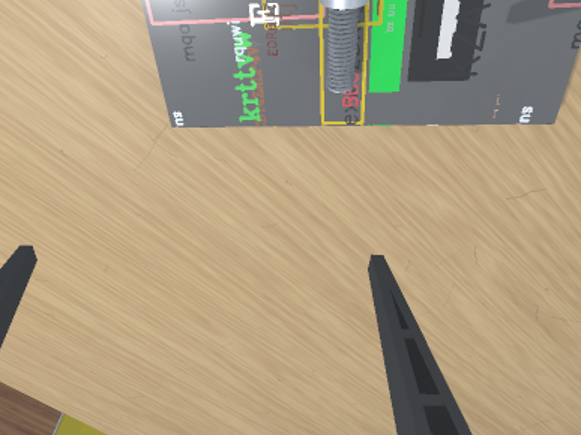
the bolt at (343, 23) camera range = 20.4 centimetres.
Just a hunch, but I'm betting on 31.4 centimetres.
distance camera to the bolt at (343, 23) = 20.4 centimetres.
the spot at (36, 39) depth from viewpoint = 24.8 centimetres.
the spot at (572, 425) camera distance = 43.2 centimetres.
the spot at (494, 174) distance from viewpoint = 27.8 centimetres.
